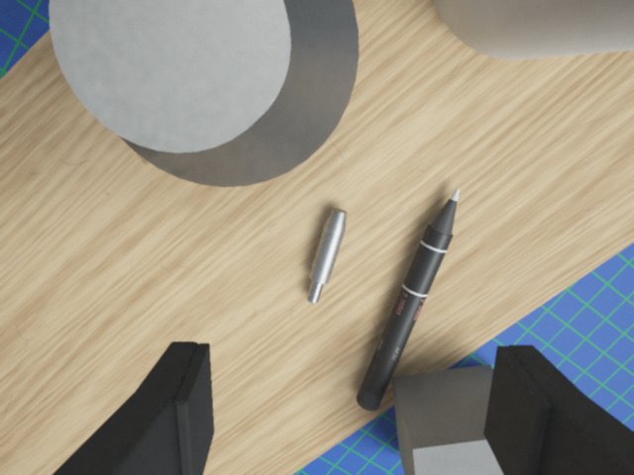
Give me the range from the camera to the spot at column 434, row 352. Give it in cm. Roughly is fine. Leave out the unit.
22
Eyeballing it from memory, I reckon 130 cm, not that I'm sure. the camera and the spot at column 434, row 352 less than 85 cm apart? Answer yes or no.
Yes
